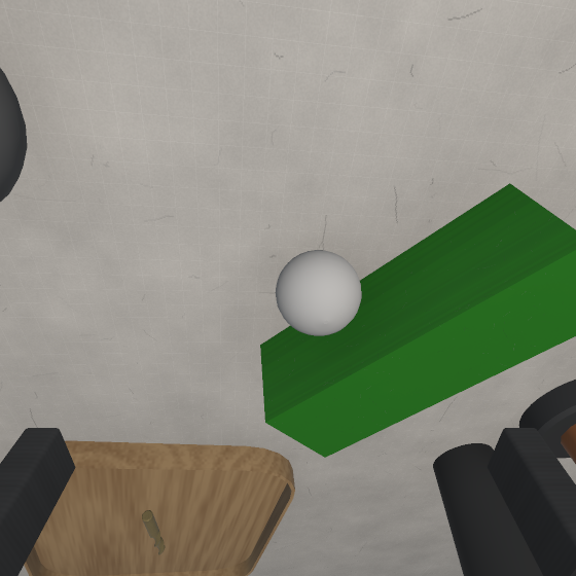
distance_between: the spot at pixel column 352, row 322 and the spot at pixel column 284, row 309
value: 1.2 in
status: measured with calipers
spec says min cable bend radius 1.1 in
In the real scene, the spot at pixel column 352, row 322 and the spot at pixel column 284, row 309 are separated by 1.2 in, point to point.
